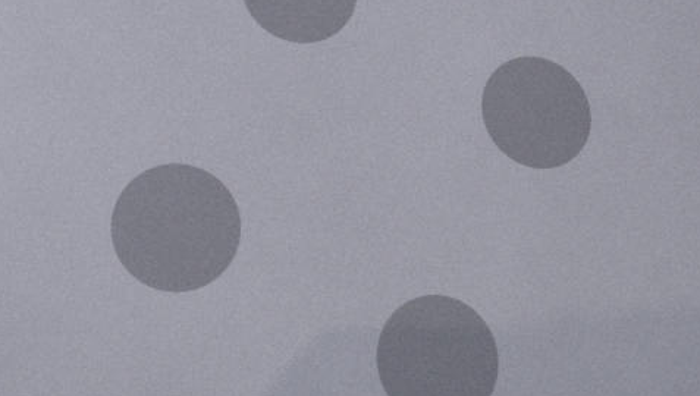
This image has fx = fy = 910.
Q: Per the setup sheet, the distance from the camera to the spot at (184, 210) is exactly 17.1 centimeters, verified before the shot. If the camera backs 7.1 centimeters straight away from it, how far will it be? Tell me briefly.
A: That comes to 24.2 centimeters.
